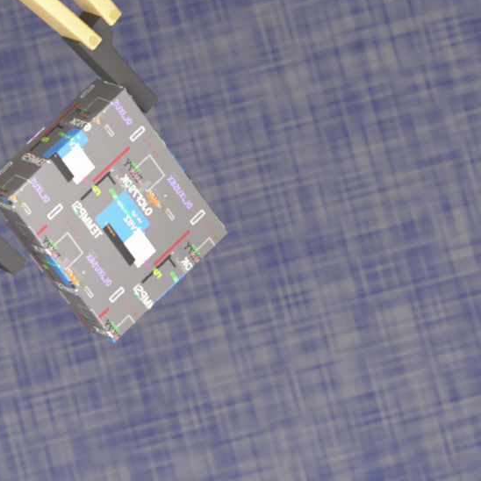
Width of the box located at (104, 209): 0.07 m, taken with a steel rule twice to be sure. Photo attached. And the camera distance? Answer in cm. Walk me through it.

Real size = 7.0 cm (from the question)
Opposite edges: (36, 262), (174, 158)
Apparent size = sqrt((174 - 36)^2 + (262 - 158)^2) = 173 px
Focal length: about 3760 px
Distance from the camera = focal length * real size / apparent size = 3760 * 7.0 / 173 = 152.1 cm
